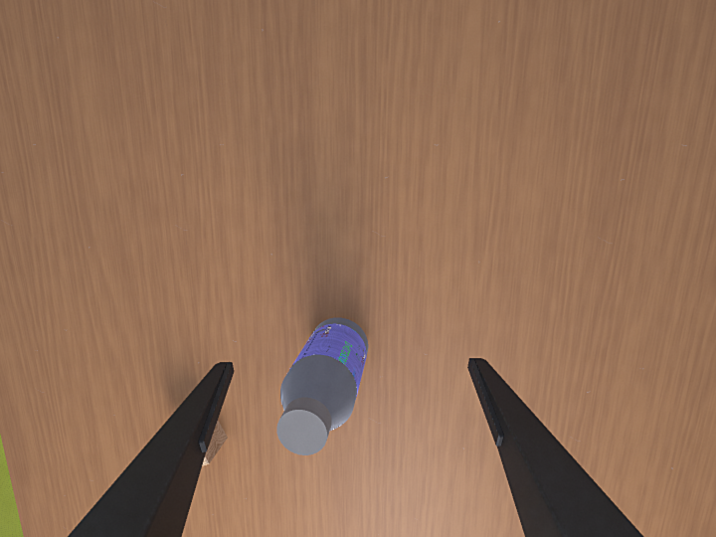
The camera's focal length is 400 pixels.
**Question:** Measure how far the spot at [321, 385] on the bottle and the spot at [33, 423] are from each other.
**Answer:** 36.7cm

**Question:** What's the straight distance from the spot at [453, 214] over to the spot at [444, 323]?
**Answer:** 9.1cm

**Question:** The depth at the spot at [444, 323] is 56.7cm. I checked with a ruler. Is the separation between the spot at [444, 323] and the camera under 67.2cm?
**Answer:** yes

